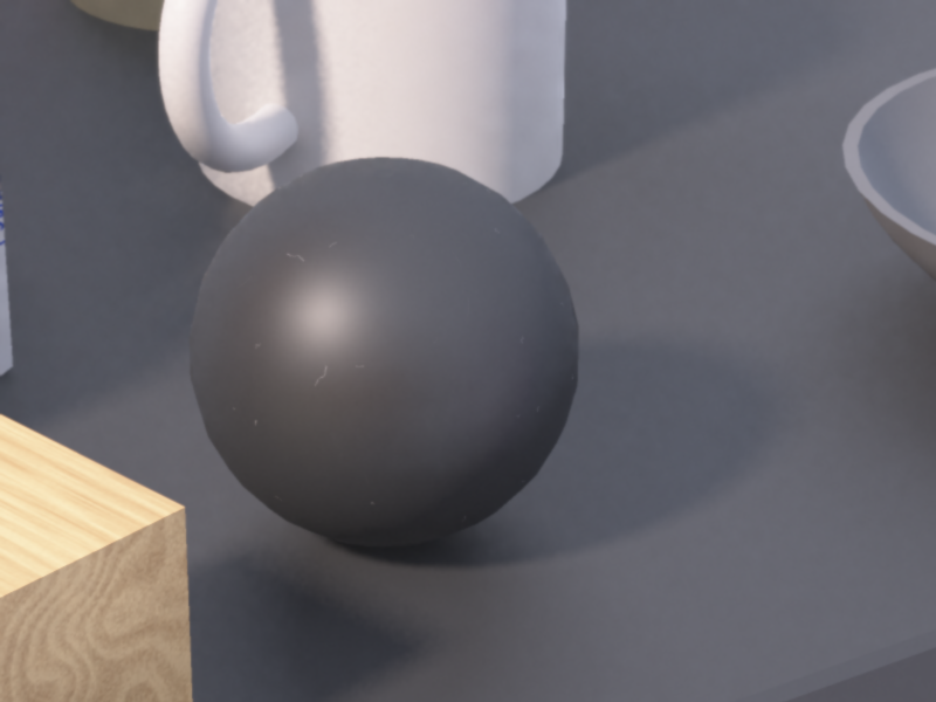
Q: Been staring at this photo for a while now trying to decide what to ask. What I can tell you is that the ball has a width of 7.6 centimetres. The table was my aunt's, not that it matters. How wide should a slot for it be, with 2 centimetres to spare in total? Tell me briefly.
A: Going by the figure you gave, it's 9.6 centimetres.
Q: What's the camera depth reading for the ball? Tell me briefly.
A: The ball sits 63 centimetres from the camera.
